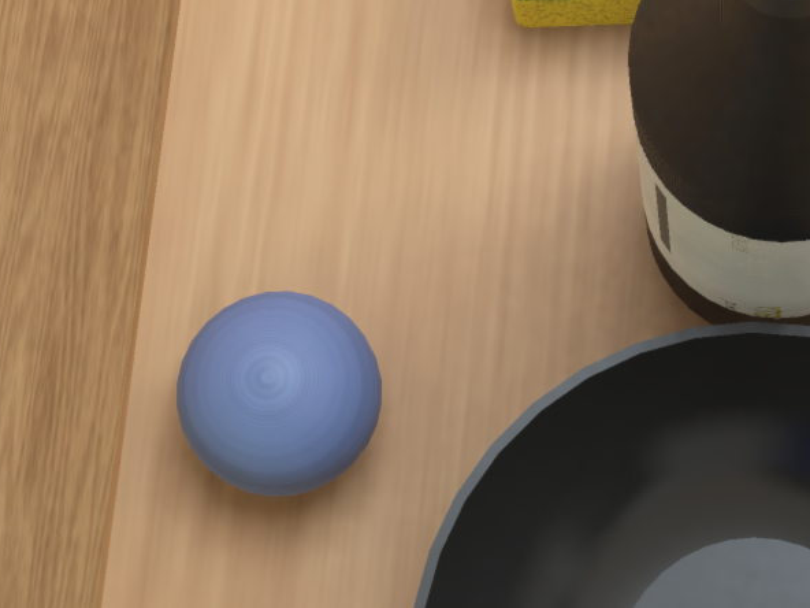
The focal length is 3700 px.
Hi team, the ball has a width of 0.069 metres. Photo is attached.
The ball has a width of 0.069 metres.
